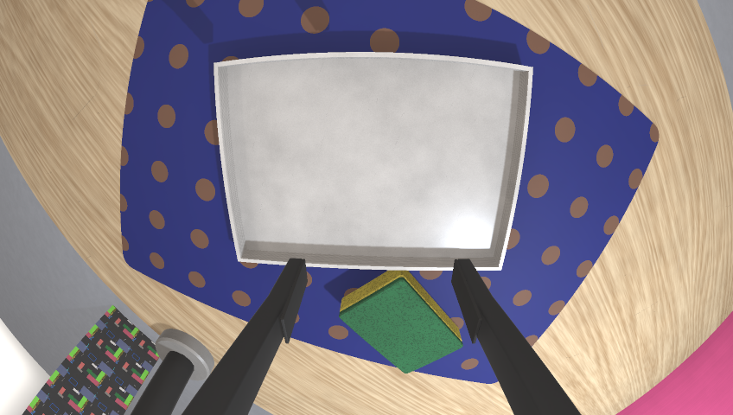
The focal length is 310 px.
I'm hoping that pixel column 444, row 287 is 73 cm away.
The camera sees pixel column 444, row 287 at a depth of 29.6 cm.
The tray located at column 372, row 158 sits 24.6 cm from the camera.
